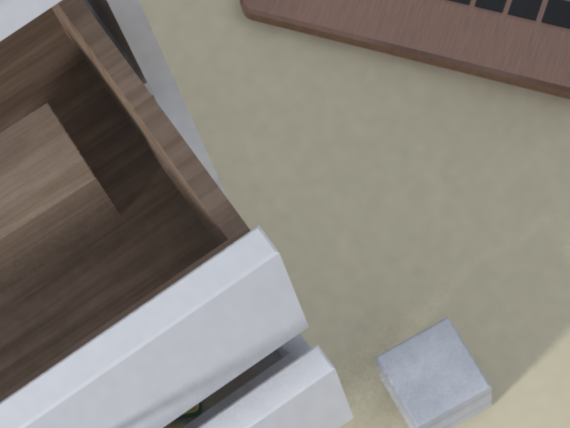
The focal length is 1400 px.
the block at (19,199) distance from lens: 52.2 cm
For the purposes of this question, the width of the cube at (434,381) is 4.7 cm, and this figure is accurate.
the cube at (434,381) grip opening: 4.7 cm
